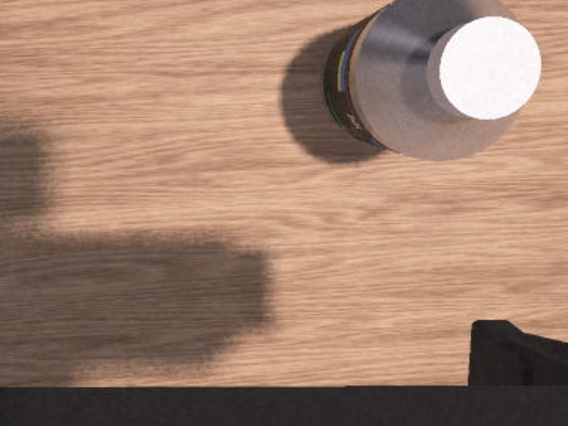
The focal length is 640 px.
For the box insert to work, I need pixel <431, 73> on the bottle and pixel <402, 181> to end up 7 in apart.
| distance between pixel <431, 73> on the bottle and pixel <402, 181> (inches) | 5.5 |
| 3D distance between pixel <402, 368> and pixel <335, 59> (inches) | 6.9 |
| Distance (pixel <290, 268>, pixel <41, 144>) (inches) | 5.8 |
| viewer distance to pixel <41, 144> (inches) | 12.6 |
